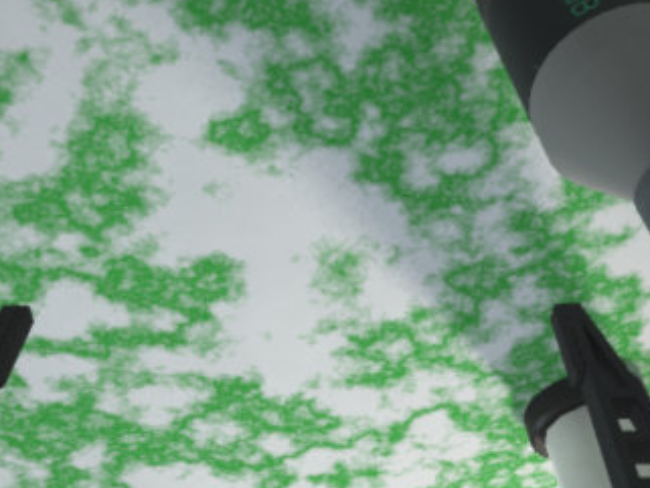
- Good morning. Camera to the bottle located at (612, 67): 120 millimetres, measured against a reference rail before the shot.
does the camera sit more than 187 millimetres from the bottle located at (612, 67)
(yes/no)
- No
